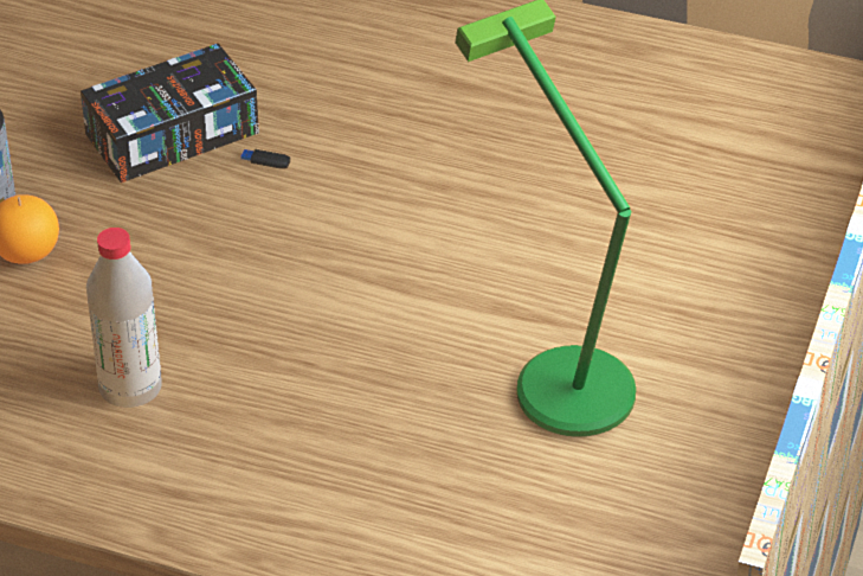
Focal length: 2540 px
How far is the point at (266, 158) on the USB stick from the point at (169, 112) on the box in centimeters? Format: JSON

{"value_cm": 11}

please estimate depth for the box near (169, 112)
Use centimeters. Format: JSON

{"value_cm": 268}

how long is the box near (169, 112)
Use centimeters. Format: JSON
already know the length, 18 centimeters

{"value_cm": 18}

